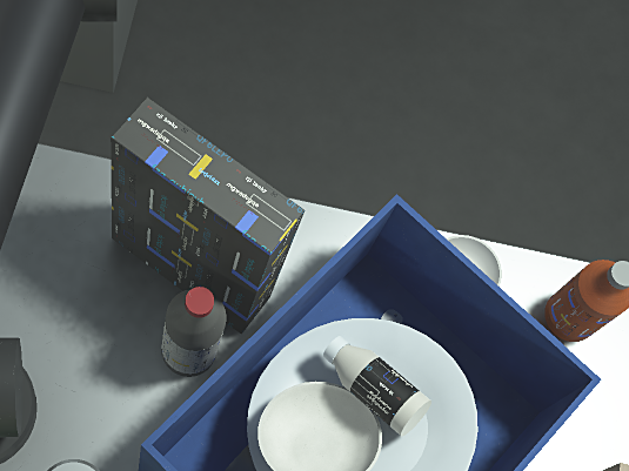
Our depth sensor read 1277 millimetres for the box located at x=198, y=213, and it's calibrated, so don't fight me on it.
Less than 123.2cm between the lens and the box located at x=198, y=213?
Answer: Nope
